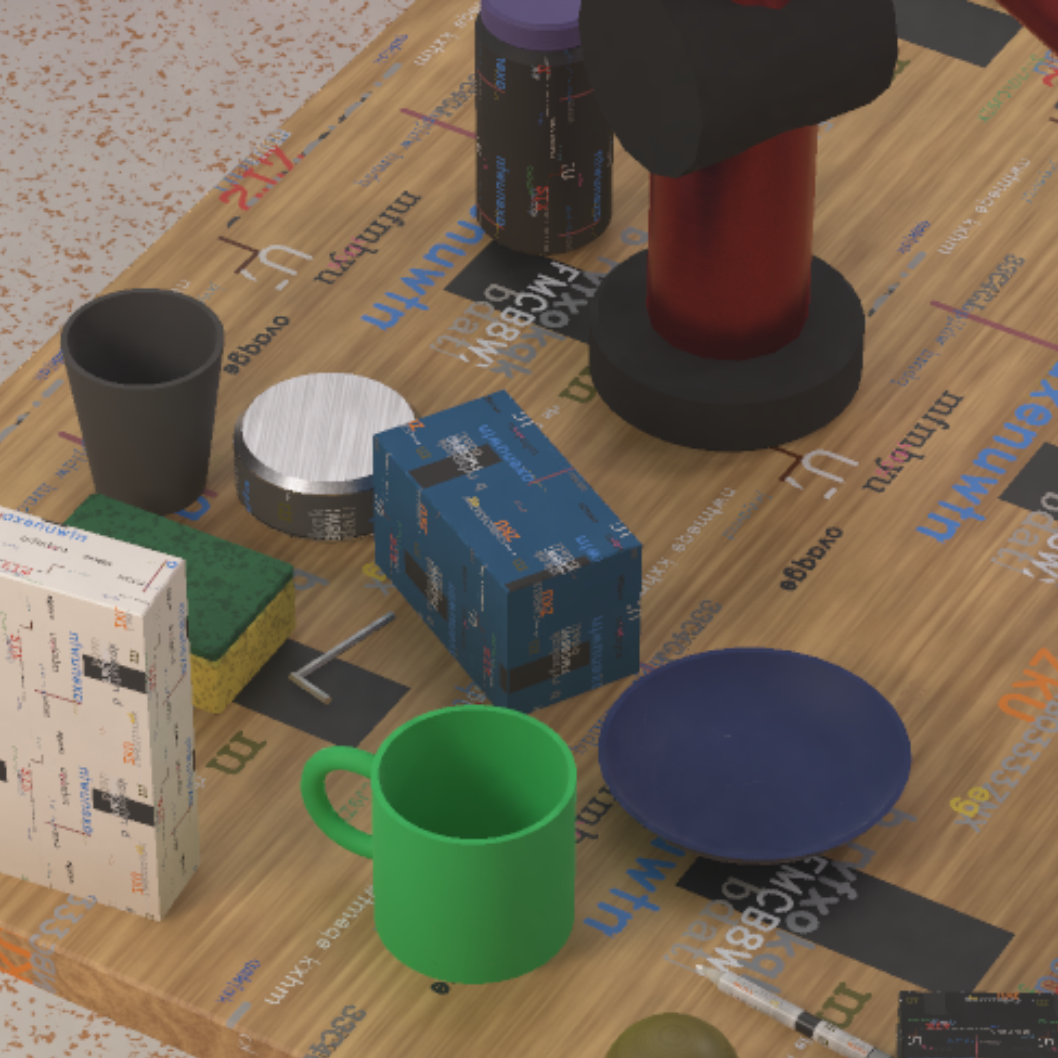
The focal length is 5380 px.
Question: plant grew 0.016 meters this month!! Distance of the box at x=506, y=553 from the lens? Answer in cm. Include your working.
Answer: Actual size ≈ 9.7 cm
Opposite edges: (424, 621), (589, 484)
Size in the image = √((589 − 424)² + (621 − 484)²) = 214 px
Depth = focal length × actual size / size in the image = 5380 × 9.7 / 214 = 243.9 cm
